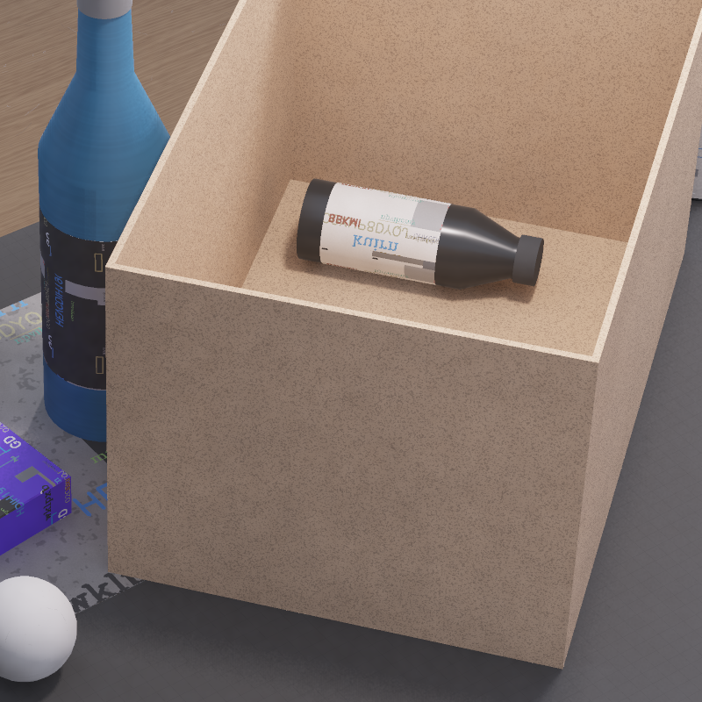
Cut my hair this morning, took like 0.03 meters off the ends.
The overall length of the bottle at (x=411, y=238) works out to 0.15 meters.
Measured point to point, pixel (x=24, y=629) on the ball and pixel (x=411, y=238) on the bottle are 0.41 meters apart.
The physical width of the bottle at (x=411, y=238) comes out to 0.05 meters.
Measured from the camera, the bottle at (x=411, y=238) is 2.03 meters away.
